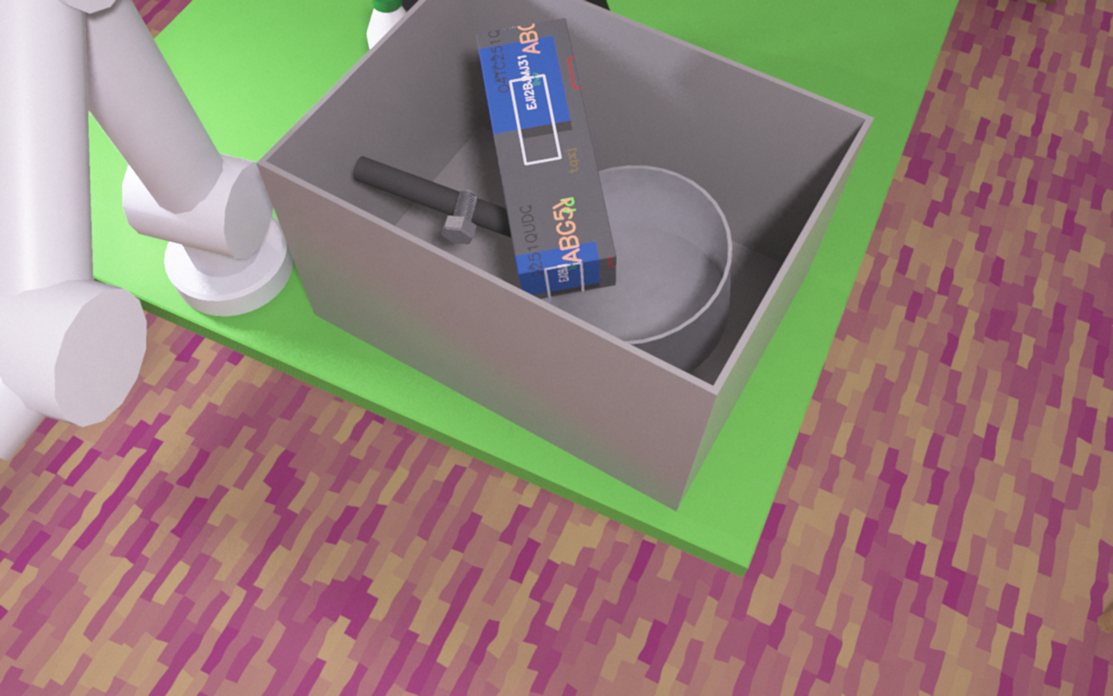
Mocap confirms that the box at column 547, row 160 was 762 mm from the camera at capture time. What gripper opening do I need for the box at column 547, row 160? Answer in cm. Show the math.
Distance: about 76.2 cm (as stated)
Edges: (499, 168), (593, 151)
Size in the image = sqrt((593 - 499)^2 + (168 - 151)^2) = 96 px
Focal length: about 940 px
Real size = distance * size in the image / focal length = 76.2 * 96 / 940 = 7.8 cm
